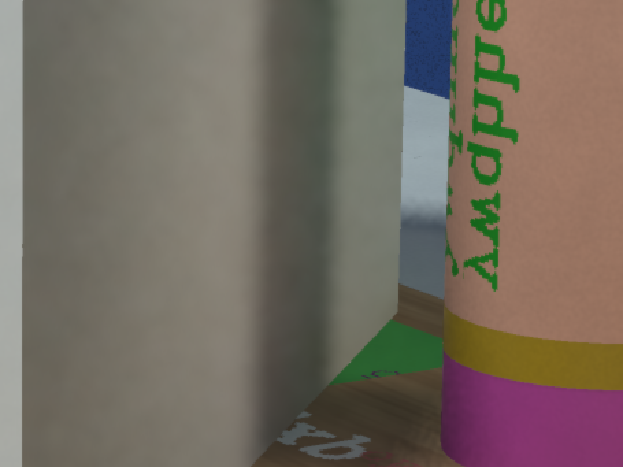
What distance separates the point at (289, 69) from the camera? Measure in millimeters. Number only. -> 496
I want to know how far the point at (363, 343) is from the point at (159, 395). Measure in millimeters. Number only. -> 121
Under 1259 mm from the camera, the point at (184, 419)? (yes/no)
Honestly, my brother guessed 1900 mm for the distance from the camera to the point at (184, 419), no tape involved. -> Yes
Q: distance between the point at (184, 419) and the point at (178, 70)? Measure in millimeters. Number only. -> 48
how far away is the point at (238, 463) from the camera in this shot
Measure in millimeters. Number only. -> 484
